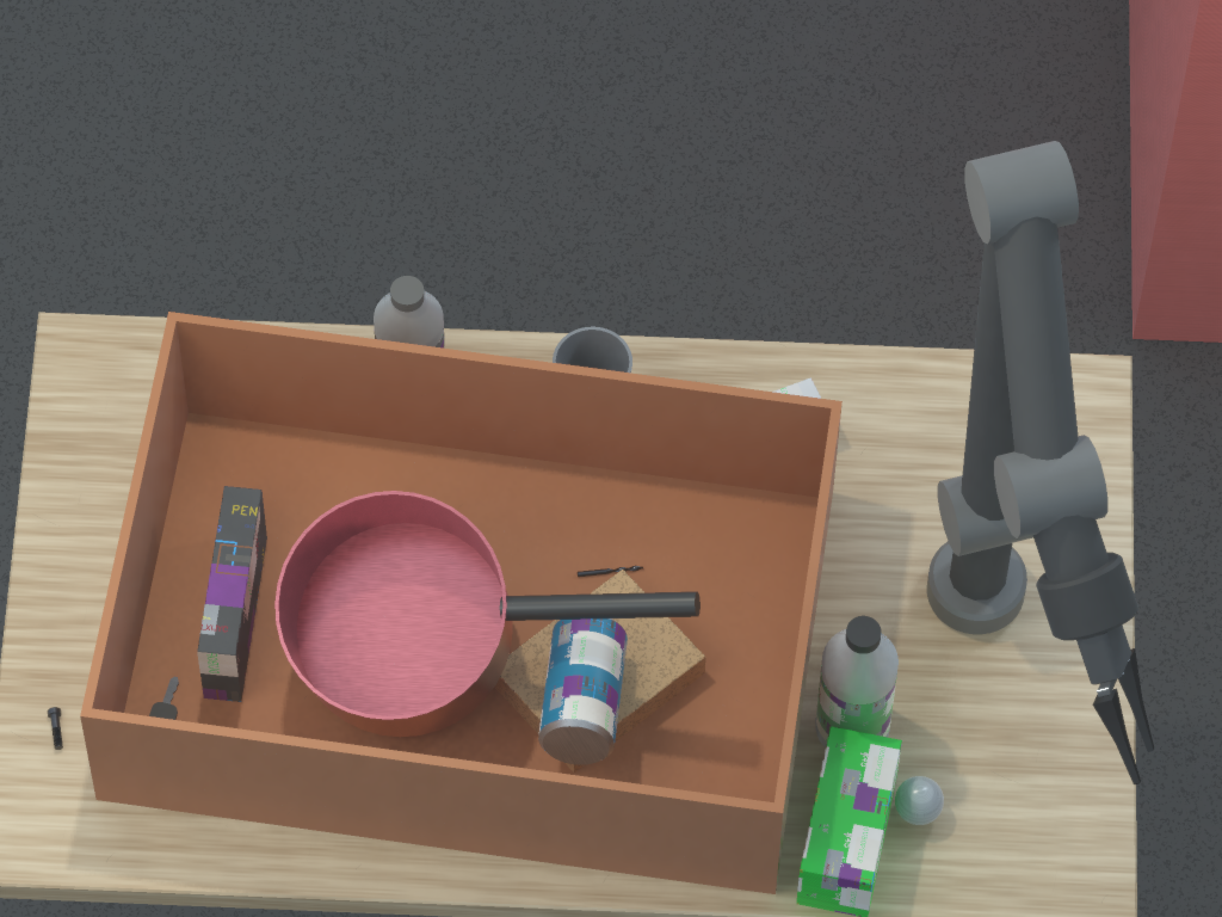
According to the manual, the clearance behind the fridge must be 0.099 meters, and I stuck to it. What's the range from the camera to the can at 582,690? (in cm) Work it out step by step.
True span ≈ 6.4 cm
Endpoints: (546, 685), (619, 695)
Apparent span = sqrt((619 - 546)^2 + (695 - 685)^2) = 74 px
Focal length ≈ 5070 px
Distance = focal length * true span / apparent span = 5070 * 6.4 / 74 = 438.5 cm
